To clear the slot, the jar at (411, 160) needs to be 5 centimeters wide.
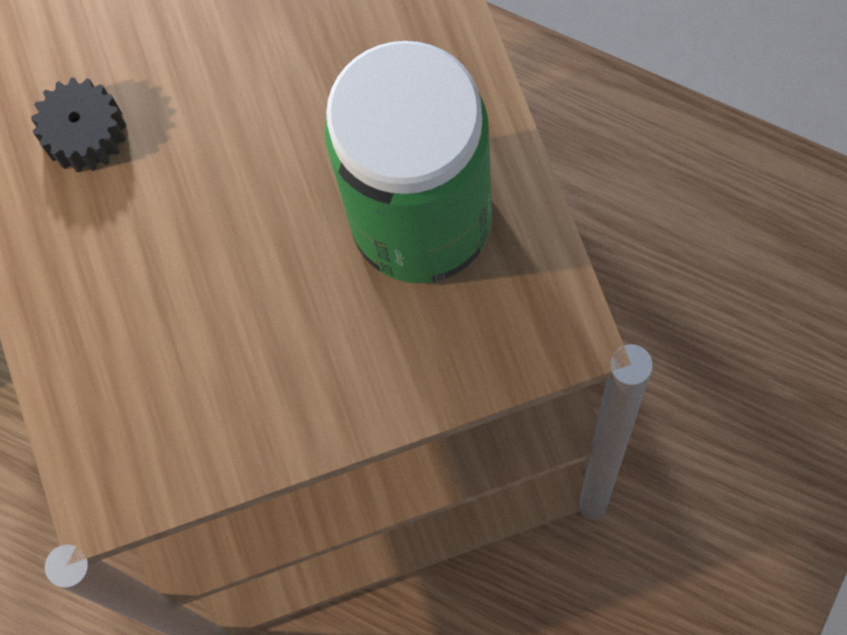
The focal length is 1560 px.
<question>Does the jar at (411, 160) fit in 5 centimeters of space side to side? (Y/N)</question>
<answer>N.</answer>
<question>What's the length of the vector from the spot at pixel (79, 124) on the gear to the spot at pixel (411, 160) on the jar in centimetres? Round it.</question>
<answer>22 centimeters.</answer>
